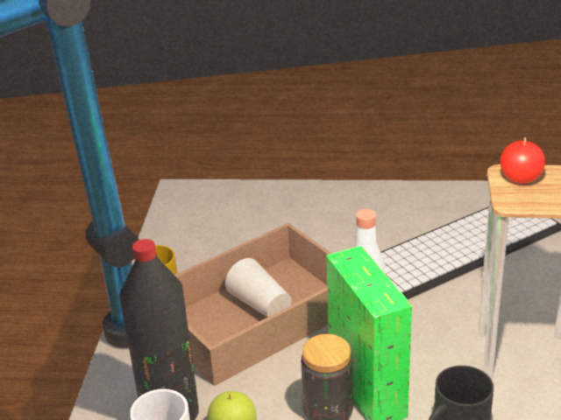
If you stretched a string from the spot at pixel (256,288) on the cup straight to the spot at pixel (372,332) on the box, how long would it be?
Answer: 33 centimetres
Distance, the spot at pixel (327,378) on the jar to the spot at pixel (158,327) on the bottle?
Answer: 25 centimetres or so.
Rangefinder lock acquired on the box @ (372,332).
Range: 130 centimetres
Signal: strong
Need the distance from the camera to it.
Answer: It's 130 centimetres.
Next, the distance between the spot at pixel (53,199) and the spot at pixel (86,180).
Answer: Straight line: 182 centimetres.
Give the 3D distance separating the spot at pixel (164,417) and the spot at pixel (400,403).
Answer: I get 35 centimetres.
